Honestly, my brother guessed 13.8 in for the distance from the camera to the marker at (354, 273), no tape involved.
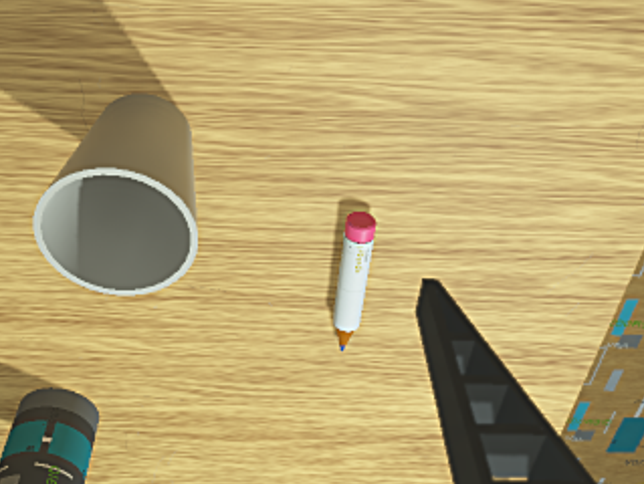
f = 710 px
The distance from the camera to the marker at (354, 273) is 15.4 in.
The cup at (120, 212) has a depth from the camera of 13.1 in.
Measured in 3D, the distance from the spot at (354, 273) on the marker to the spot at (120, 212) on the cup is 5.2 in.
